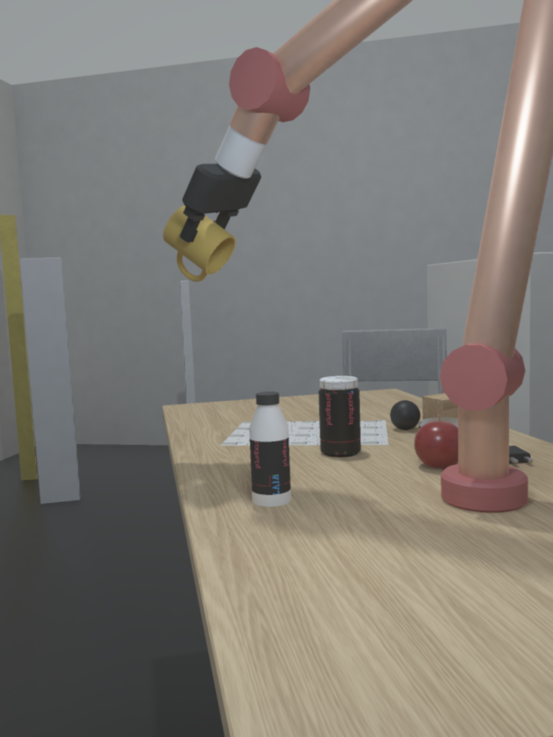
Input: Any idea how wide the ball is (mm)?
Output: about 54 millimetres
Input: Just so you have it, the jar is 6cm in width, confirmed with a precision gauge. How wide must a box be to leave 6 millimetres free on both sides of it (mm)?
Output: 72 millimetres
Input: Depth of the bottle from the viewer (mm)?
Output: about 744 millimetres
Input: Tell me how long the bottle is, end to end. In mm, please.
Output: about 134 millimetres
